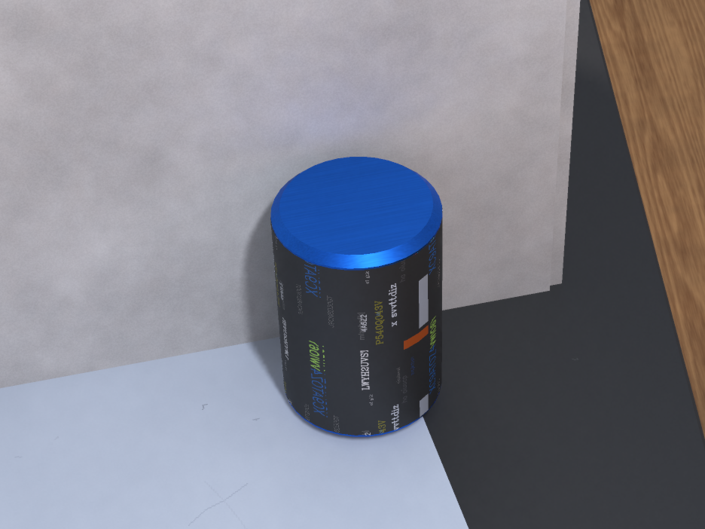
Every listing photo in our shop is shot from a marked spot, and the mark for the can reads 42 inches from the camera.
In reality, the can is 4 inches wide.
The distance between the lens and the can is 42 inches.
